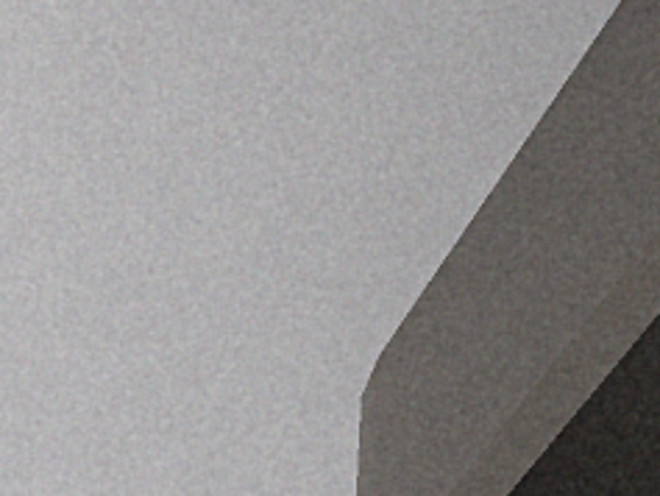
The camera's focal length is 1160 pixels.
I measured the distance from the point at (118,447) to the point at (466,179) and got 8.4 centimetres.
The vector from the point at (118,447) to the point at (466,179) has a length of 8.4 centimetres.
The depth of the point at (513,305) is 15.2 centimetres.
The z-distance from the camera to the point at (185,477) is 21.9 centimetres.
